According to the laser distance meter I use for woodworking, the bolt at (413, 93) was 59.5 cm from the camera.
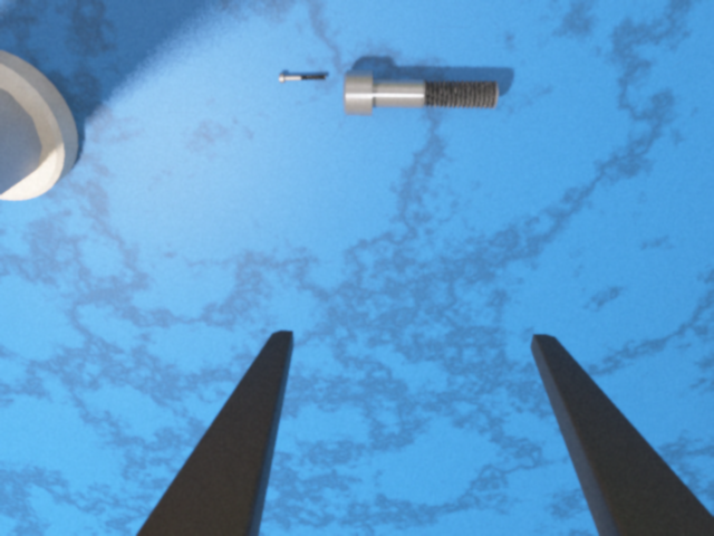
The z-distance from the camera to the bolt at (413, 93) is 59.5 cm.
